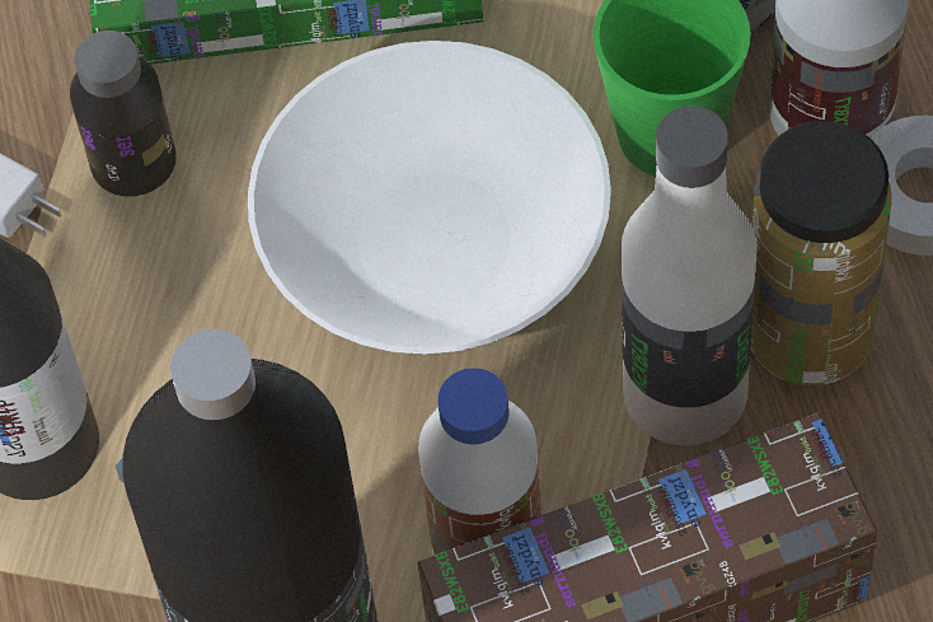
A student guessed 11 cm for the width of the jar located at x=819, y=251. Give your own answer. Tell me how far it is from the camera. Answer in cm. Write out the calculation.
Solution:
Physical span ≈ 5.7 cm
Opposite edges: (756, 252), (883, 253)
Span in pixels = √((883 - 756)² + (253 - 252)²) = 127 px
Focal length ≈ 3140 px
Depth = focal length · physical span / span in pixels = 3140 · 5.7 / 127 = 140.9 cm
